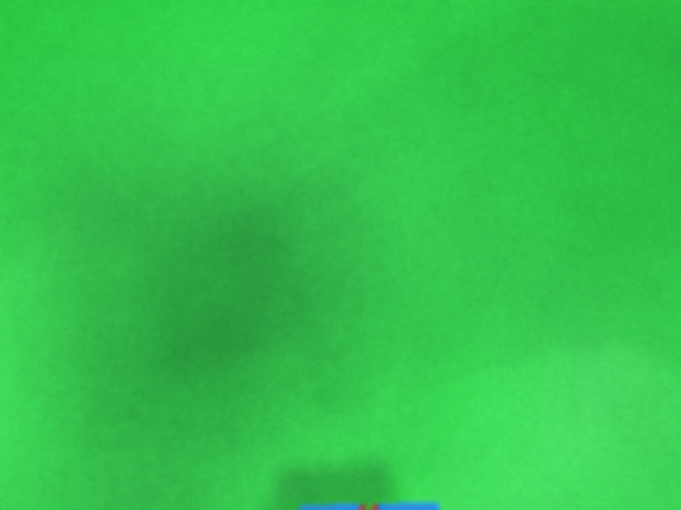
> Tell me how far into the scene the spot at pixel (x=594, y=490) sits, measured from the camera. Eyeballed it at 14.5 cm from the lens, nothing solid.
17 cm.
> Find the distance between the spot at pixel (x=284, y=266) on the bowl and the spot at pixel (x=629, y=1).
5.4 cm.
